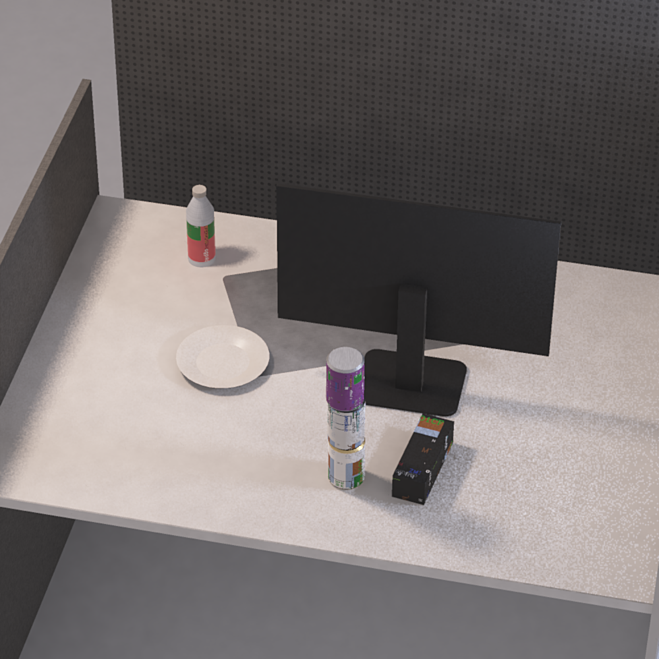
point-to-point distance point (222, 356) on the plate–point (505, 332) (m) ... 0.6
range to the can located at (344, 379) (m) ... 4.7
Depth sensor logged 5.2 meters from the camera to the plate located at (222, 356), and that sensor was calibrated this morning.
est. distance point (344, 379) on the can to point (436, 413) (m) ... 0.4
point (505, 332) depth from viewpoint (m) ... 5
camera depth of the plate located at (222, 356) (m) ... 5.2
